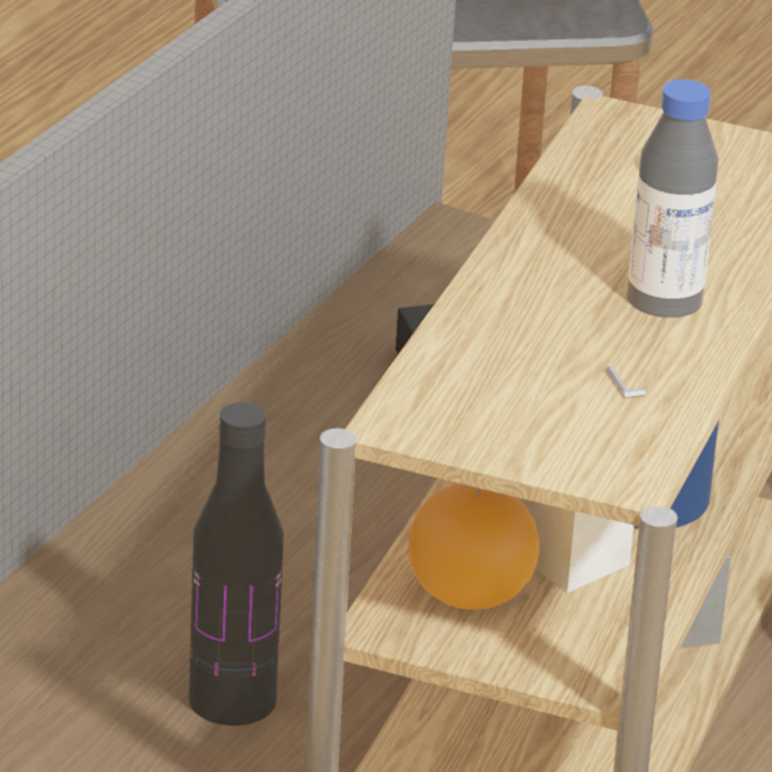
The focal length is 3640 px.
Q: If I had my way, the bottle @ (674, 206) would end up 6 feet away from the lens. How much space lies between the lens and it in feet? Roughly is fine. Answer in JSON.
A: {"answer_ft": 8}
